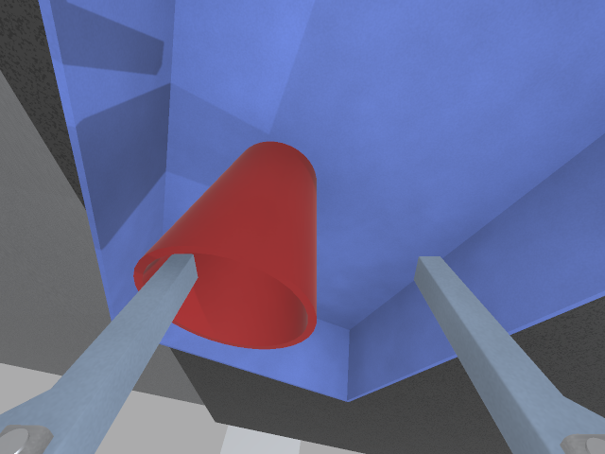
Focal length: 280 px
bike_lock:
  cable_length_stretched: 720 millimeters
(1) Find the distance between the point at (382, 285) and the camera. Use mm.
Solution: ~210 mm
